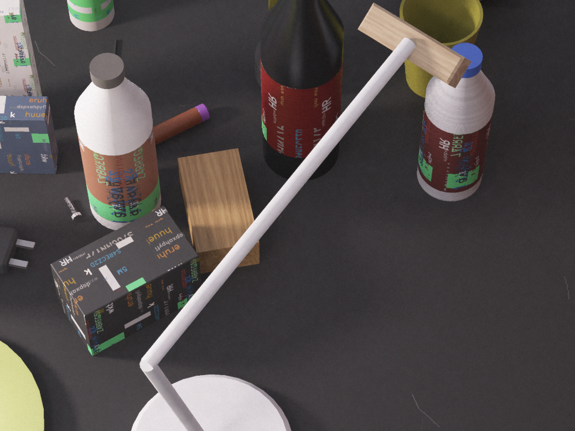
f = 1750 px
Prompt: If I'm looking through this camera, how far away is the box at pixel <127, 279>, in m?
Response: 1.57 m

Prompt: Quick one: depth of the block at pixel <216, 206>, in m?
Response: 1.65 m

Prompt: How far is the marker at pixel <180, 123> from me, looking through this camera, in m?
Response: 1.73 m

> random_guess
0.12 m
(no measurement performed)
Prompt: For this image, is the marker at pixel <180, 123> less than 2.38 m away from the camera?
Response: yes

